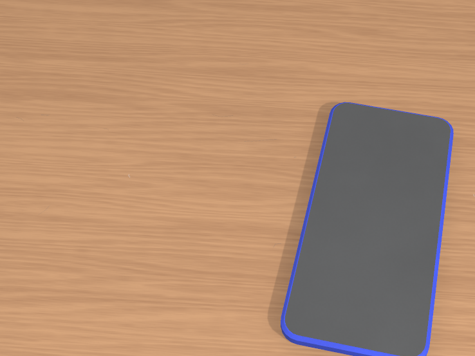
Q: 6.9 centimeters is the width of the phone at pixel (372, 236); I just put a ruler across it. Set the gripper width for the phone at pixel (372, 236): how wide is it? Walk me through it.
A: Real size ~ 6.9 cm (from the question)
So the width is 6.9 cm.
